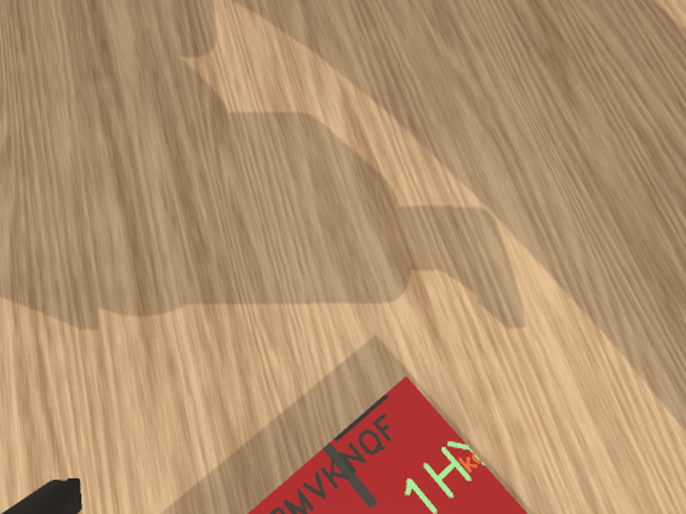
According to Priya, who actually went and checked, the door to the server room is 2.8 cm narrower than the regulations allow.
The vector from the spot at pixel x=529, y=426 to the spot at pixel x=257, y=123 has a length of 12 cm.
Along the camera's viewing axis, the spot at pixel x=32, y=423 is 15 cm out.
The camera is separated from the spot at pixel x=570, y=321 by 17 cm.
